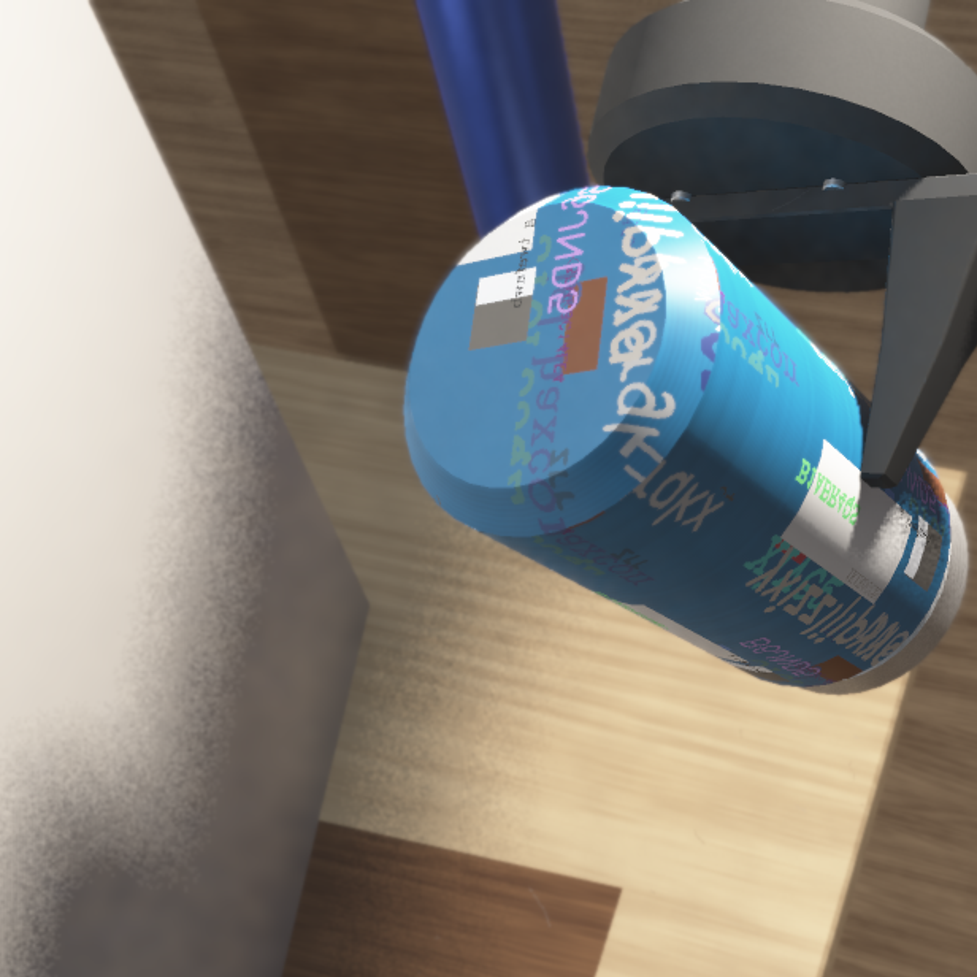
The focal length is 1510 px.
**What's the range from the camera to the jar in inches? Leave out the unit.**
8.9

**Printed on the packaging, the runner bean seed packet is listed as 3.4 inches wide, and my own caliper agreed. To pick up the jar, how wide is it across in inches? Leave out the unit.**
2.3

